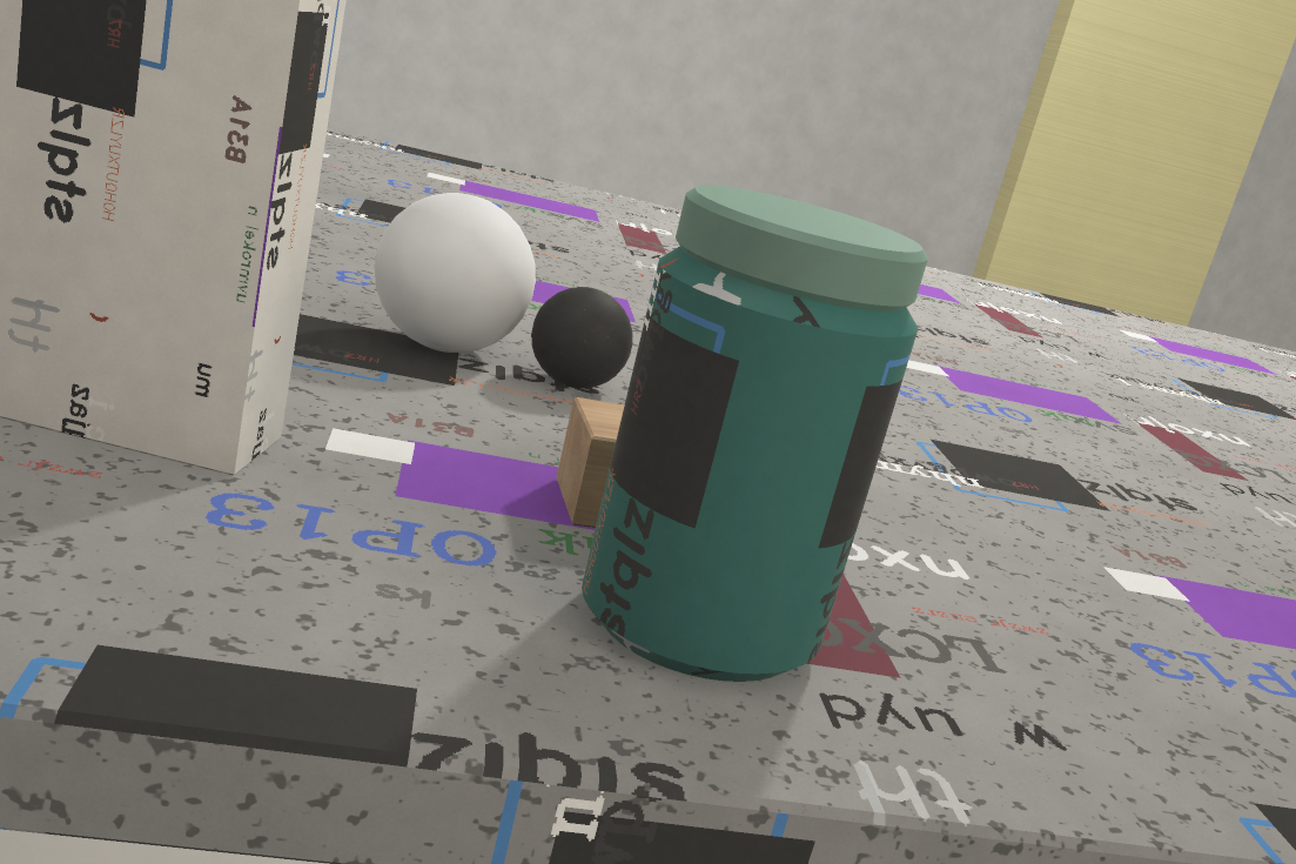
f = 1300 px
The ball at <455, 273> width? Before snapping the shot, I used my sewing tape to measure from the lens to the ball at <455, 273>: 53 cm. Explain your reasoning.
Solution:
Distance ≈ 53.0 cm, as given
Edge pixels: (375, 272), (535, 272)
Size in pixels = 535 - 375 = 160 px
Actual size = distance × size in pixels / focal length = 53.0 × 160 / 1300 = 6.5 cm
